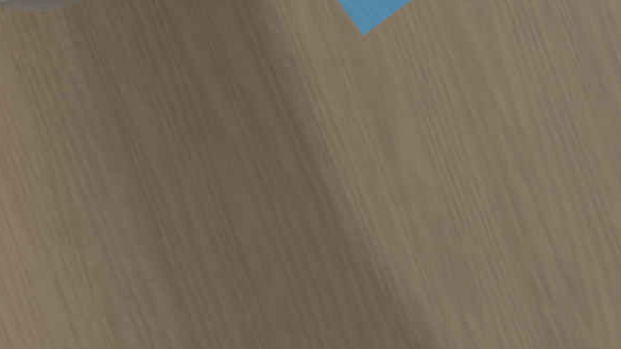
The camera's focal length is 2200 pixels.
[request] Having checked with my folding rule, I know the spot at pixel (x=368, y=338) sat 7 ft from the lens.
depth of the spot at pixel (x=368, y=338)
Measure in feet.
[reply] 7 ft
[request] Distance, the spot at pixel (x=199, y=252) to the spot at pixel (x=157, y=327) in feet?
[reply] 0.3 ft
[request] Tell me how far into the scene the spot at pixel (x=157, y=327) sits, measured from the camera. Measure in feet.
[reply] 7 ft
